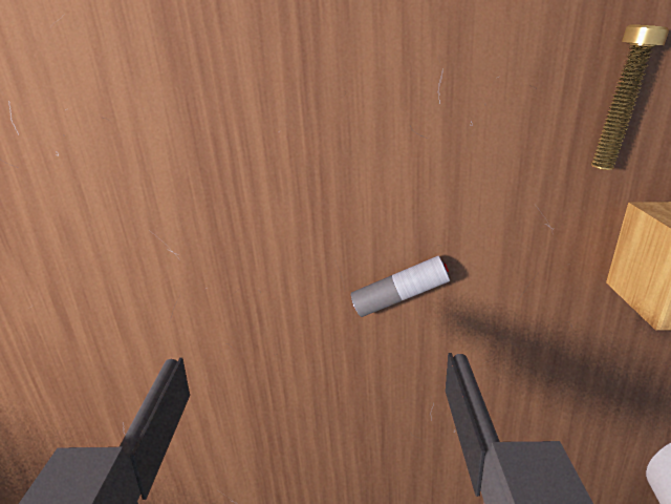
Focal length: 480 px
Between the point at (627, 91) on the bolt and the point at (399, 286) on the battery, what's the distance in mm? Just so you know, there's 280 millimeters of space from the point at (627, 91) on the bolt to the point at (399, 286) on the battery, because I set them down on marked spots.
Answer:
280 millimeters
